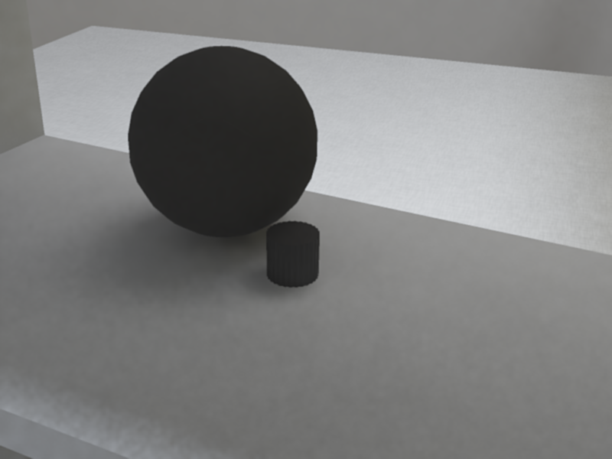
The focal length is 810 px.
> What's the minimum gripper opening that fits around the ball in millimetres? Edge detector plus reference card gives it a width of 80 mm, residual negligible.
80 mm
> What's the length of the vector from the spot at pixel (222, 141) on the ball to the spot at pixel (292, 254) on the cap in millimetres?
~53 mm
